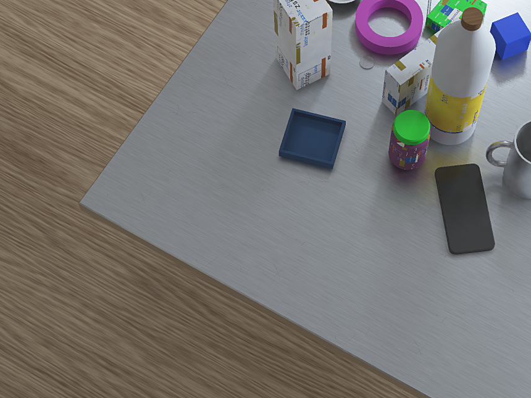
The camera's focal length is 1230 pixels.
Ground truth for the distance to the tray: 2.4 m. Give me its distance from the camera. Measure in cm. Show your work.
Distance from the camera: about 240.0 cm (your figure)
Answer: 240.0 cm
